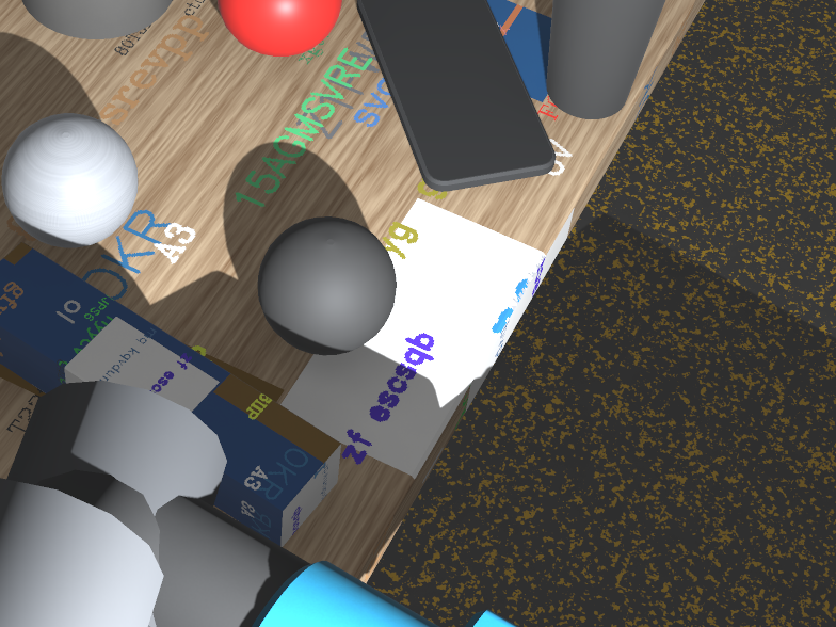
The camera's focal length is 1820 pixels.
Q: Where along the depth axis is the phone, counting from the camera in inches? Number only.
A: 39
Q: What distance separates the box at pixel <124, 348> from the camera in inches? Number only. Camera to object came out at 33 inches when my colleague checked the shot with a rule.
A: 33
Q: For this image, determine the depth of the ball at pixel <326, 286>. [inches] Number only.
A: 33
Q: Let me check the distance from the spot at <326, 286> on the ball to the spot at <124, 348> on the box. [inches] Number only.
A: 4
